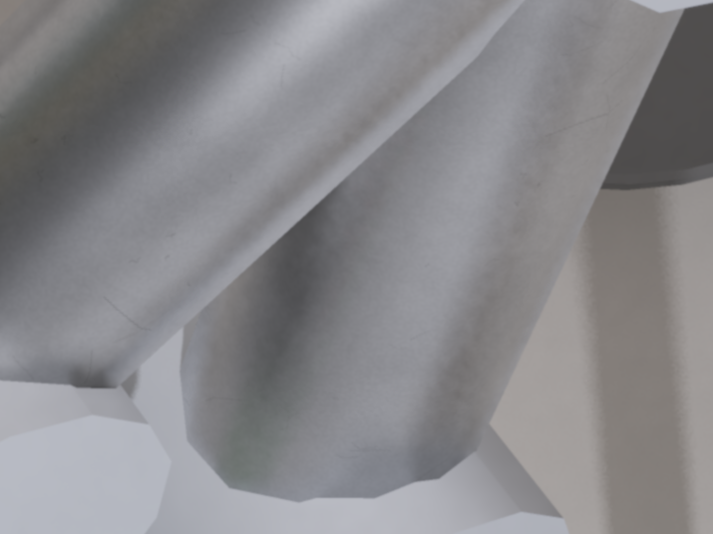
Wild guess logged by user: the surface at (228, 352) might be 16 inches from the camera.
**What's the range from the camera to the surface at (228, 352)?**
29.7 inches.

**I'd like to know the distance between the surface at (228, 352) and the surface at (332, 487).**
Just about 1.5 inches.

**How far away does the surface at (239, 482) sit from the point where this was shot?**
The depth is 30.3 inches.

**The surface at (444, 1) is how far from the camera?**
That's 25.4 inches.

